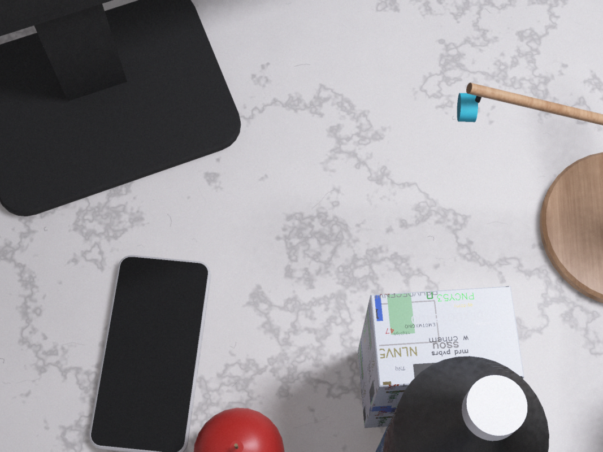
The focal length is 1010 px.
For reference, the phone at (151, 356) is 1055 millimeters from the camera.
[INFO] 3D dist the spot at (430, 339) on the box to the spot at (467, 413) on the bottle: 220 millimeters
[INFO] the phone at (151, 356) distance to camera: 1055 millimeters
